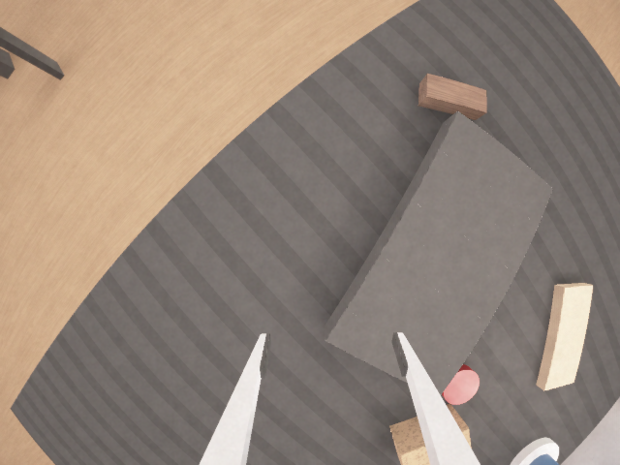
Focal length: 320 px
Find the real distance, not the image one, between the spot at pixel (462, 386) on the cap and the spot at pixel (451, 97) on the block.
Roughly 31.1 cm
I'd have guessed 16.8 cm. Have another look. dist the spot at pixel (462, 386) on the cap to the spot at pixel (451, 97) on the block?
Roughly 31.1 cm
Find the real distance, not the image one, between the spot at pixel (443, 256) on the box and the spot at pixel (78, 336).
Roughly 43.9 cm
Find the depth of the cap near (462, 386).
Roughly 30 cm
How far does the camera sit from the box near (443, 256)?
Roughly 27.4 cm
